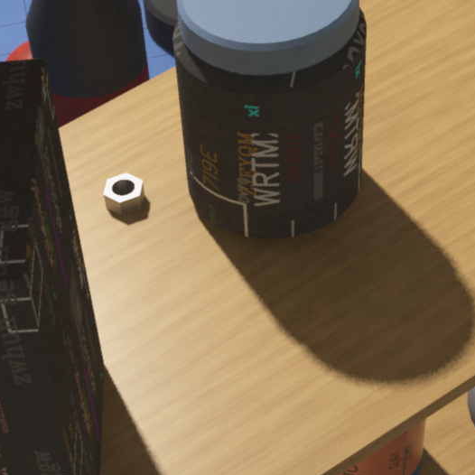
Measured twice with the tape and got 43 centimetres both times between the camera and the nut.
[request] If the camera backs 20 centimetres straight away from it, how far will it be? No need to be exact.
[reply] 63 centimetres
